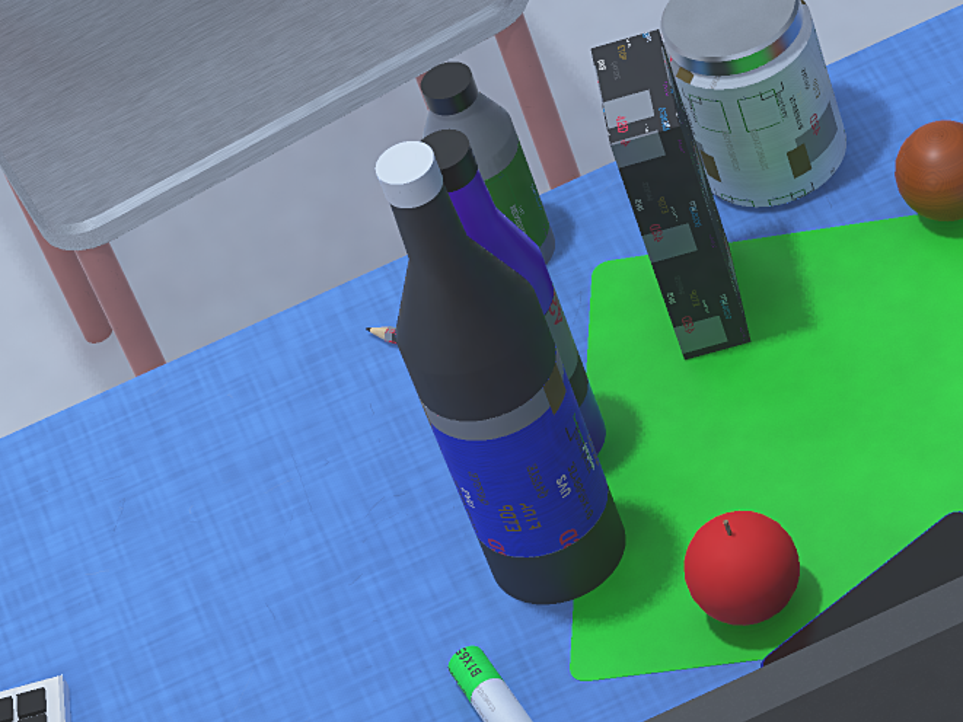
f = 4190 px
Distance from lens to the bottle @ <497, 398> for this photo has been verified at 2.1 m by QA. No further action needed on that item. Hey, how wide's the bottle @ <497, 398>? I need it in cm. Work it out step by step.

Distance = 210.0 cm (as stated)
Endpoints: (419, 397), (555, 345)
Apparent size = sqrt((555 - 419)^2 + (397 - 345)^2) = 146 px
Real size = distance * apparent size / focal length = 210.0 * 146 / 4190 = 7.3 cm
